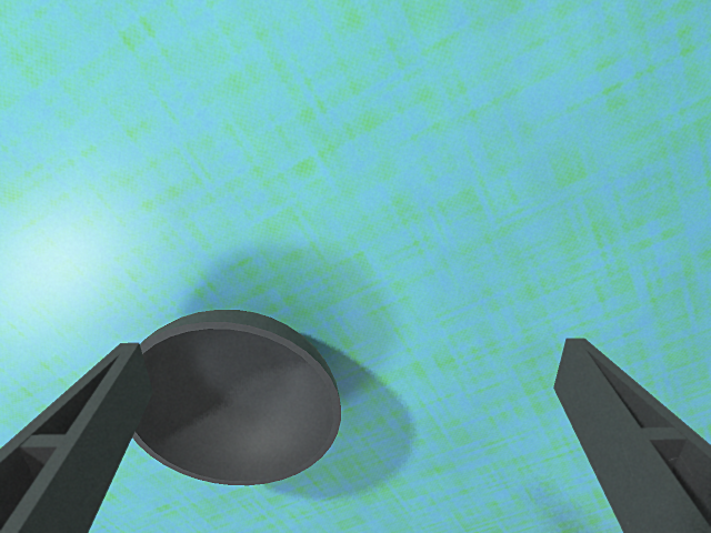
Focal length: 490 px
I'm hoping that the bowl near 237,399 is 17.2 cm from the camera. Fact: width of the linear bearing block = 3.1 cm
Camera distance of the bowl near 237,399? Approximately 22.4 cm.
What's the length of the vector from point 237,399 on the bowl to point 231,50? About 14.6 cm.
